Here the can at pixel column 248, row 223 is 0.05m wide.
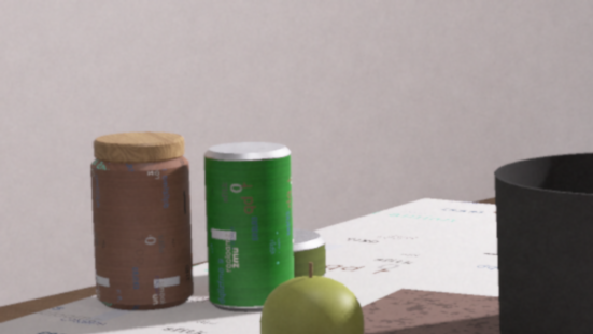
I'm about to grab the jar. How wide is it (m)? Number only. 0.06
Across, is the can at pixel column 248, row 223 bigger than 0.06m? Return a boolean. False
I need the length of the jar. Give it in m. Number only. 0.11
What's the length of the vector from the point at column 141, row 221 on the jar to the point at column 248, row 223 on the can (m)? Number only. 0.06
